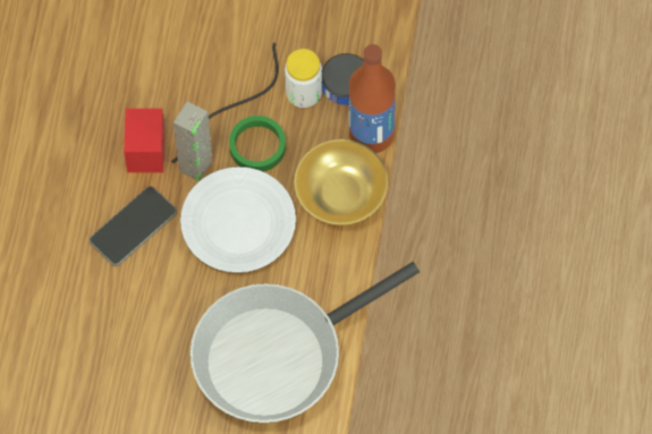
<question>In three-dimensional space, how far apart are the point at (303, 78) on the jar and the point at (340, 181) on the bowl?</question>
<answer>About 19 cm.</answer>
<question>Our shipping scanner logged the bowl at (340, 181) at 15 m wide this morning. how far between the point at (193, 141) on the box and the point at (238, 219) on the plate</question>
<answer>About 18 cm.</answer>
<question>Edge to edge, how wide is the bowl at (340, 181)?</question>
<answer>15 m can't be right. It looks like about 15 cm.</answer>
